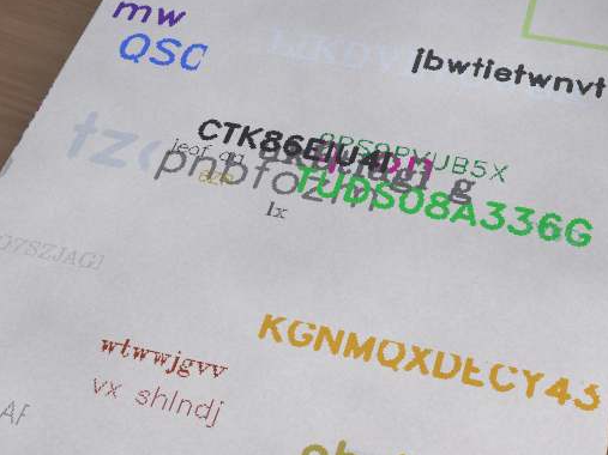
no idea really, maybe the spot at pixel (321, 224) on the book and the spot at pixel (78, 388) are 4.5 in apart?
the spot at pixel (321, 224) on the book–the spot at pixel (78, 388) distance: 2.5 in
